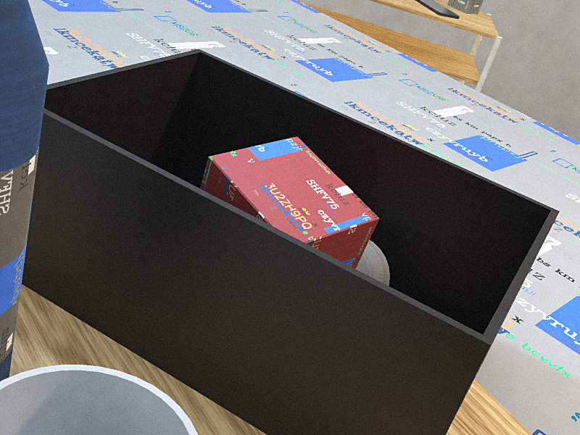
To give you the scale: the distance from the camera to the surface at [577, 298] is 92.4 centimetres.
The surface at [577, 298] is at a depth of 92.4 centimetres.
